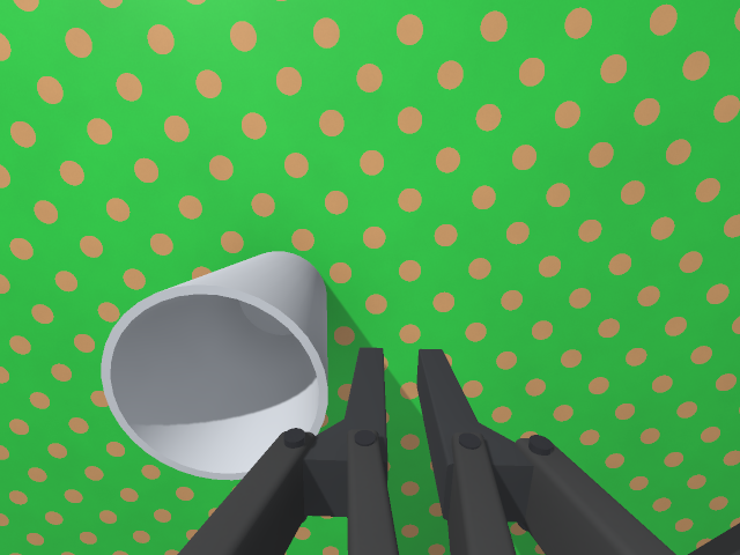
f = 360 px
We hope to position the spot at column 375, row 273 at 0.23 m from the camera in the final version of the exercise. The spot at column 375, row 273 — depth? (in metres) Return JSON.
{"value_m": 0.207}

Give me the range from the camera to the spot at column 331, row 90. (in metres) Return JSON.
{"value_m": 0.179}

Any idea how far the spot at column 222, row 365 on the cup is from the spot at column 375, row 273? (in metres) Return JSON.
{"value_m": 0.092}

